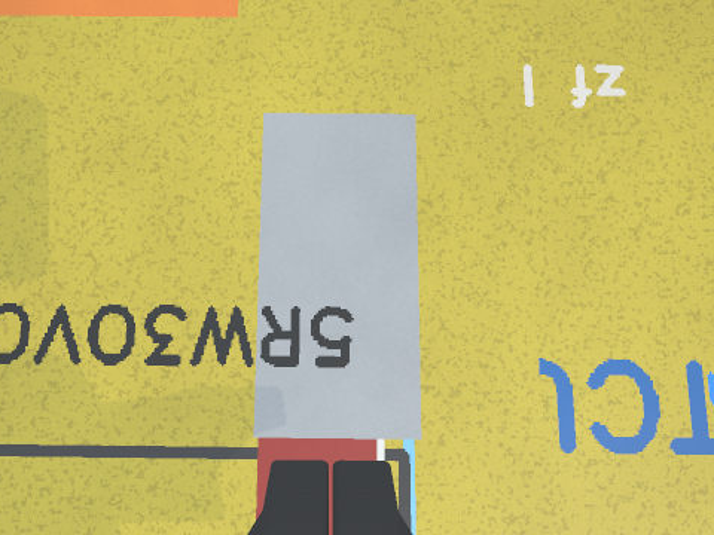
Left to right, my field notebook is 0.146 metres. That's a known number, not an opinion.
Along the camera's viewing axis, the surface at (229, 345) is 0.153 metres out.
